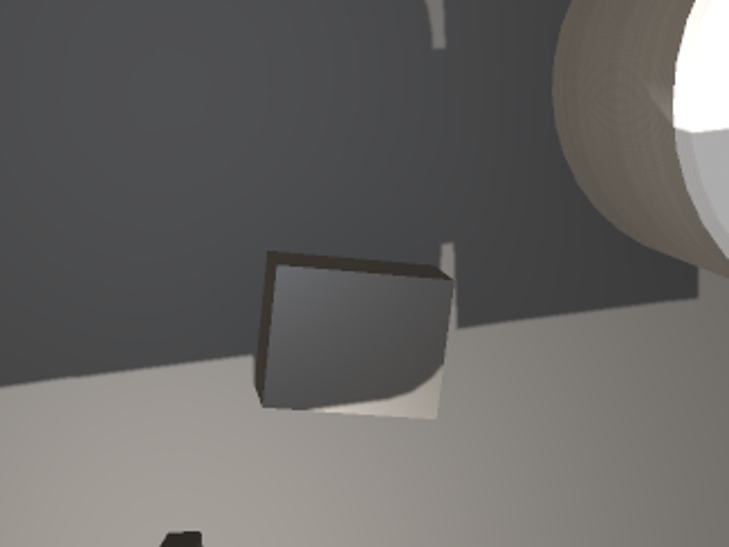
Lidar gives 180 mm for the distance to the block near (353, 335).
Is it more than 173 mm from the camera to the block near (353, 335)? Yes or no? Yes.
